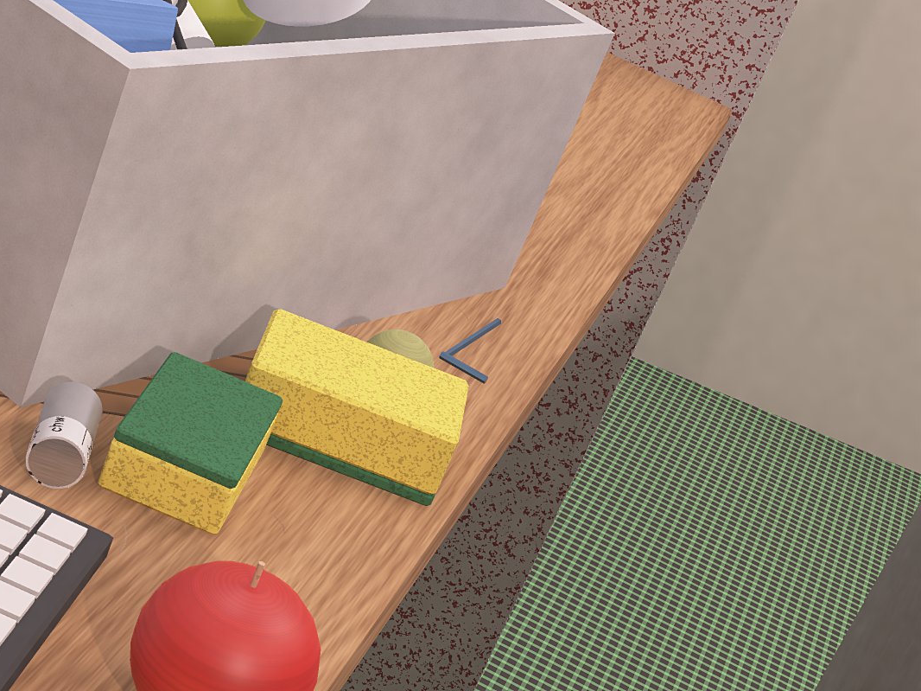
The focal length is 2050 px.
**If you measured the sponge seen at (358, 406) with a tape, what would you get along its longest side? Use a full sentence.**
The overall length of the sponge seen at (358, 406) works out to 10.3 centimetres.

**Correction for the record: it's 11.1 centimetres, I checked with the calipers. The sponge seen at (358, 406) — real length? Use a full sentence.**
The span of the sponge seen at (358, 406) along its longest direction is 11.1 centimetres.

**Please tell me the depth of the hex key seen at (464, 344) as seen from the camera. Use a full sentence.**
Seen from the camera, the hex key seen at (464, 344) lies at a depth of 123 centimetres.

